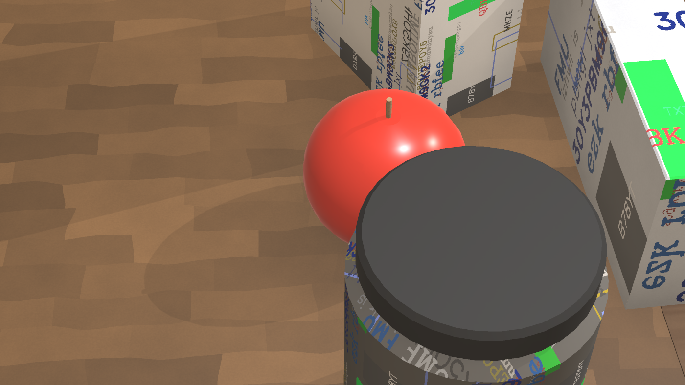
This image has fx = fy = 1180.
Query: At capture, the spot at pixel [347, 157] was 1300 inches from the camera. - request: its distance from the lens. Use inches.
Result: I think there's been a mix-up: it looks like 19.7 inches, not 1300 inches.
